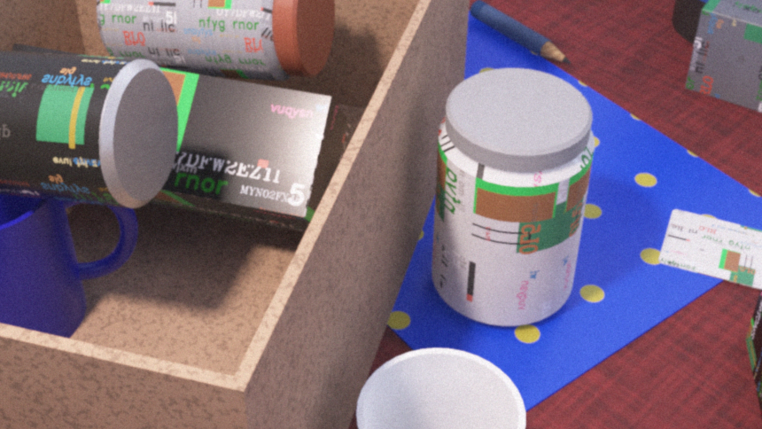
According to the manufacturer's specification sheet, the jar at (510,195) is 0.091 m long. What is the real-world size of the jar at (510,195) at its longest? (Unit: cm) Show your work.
True span = 9.1 cm (as stated)
Answer: 9.1 cm
